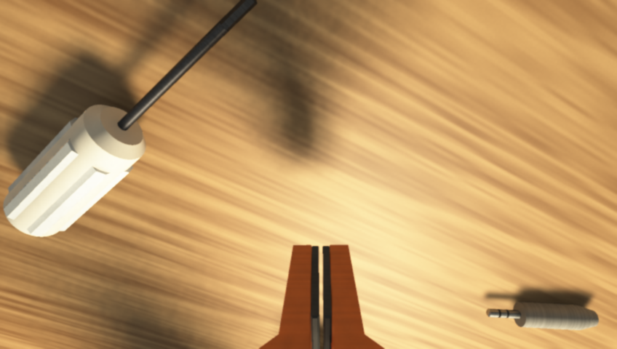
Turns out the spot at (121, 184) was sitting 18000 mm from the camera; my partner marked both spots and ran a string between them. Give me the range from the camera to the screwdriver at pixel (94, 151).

113 mm

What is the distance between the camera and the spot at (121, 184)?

I think there's been a mix-up: it looks like 145 mm, not 18000 mm.

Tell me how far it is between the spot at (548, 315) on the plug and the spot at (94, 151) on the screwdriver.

182 mm

